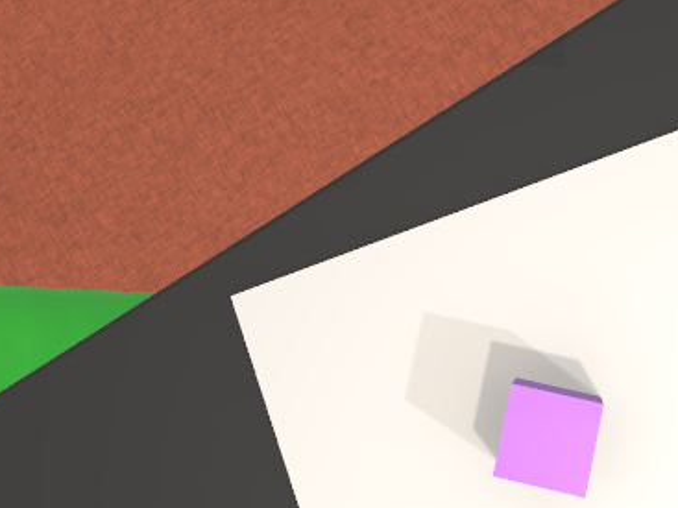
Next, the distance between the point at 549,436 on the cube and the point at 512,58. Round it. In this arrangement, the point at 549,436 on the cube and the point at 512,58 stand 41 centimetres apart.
41 centimetres
